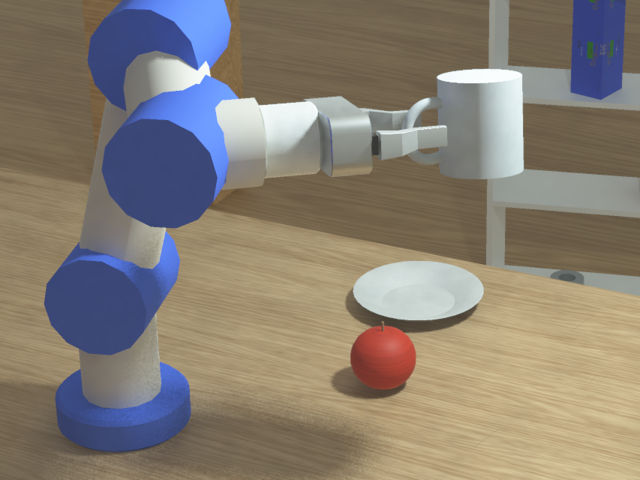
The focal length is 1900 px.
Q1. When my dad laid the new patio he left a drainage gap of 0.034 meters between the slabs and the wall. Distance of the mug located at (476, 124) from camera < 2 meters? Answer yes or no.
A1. Yes.

